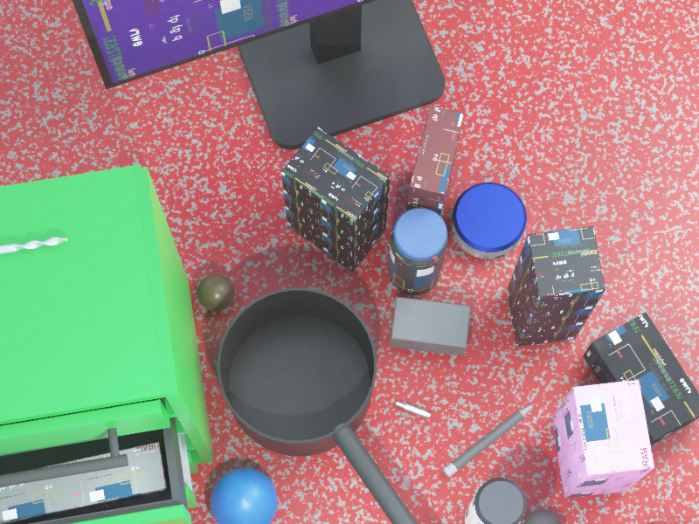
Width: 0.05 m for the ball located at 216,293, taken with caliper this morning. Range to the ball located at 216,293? The ball located at 216,293 is at a depth of 1.96 m.
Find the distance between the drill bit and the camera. Along the camera's viewing axis, the drill bit is 1.57 m out.
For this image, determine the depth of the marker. Along the camera's viewing axis, the marker is 1.94 m out.
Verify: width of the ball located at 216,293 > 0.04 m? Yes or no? yes
